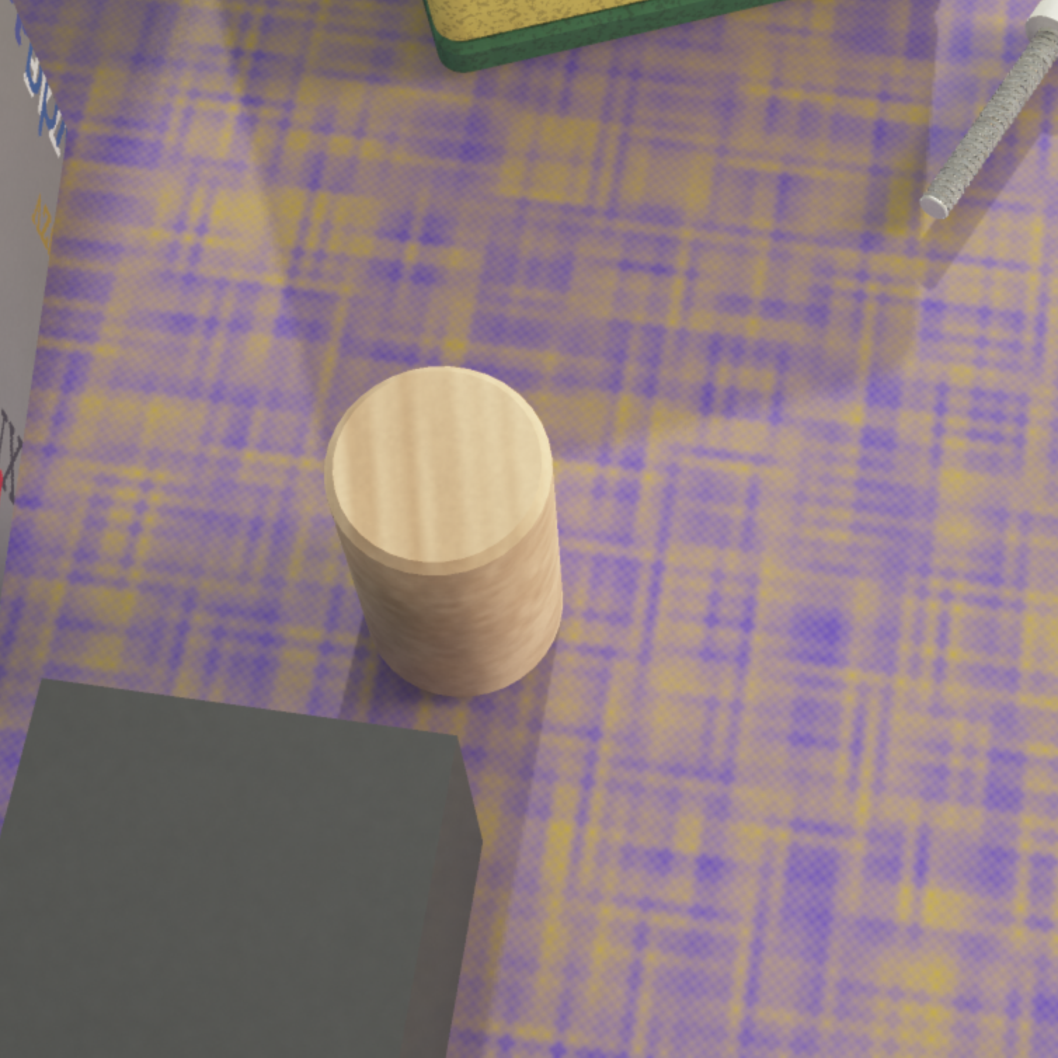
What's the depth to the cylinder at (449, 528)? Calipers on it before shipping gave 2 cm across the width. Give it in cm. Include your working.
Real size = 2.0 cm (as stated)
Edges: (349, 563), (555, 498)
Size in the image = √((555 - 349)² + (563 - 498)²) = 216 px
Focal length ≈ 2220 px
Depth = focal length × real size / size in the image = 2220 × 2.0 / 216 = 20.6 cm
